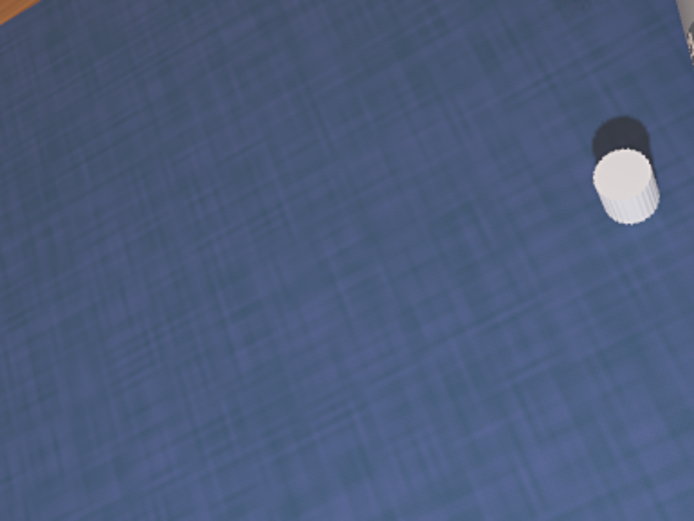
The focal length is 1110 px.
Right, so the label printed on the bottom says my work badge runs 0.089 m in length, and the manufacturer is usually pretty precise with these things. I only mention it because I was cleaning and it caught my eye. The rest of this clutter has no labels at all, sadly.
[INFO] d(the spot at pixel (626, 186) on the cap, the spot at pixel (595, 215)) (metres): 0.02
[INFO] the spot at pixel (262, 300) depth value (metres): 0.36
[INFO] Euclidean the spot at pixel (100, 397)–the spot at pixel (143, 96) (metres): 0.115
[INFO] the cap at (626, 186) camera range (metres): 0.308
